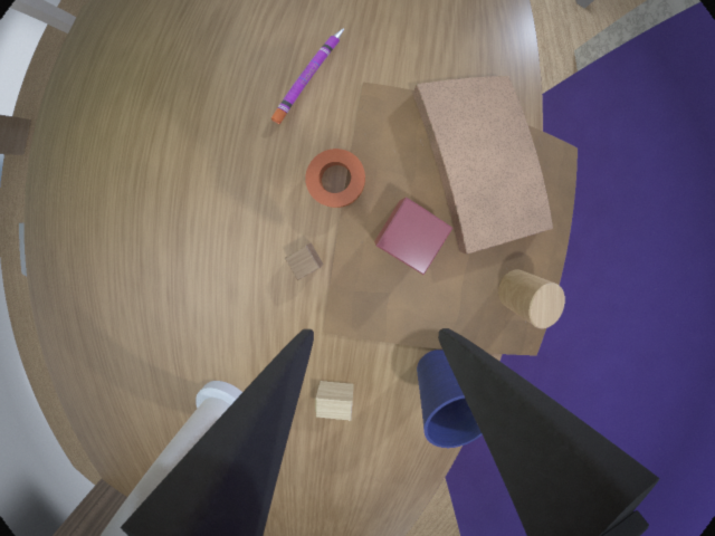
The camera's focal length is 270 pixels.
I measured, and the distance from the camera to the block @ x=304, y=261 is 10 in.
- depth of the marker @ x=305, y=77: 9.2 in
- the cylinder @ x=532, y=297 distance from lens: 8.2 in
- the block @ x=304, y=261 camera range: 10 in
